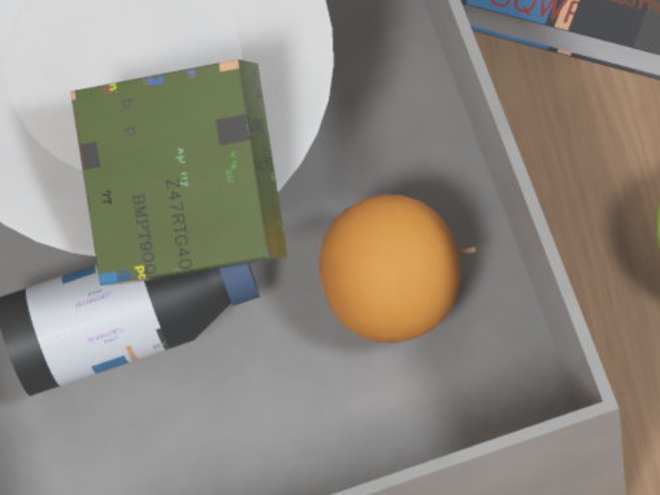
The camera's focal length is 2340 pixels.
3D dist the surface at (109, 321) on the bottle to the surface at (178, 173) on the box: 10 cm.
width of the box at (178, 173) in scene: 8 cm.
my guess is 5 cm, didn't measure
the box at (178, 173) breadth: 8 cm.
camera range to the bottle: 107 cm.
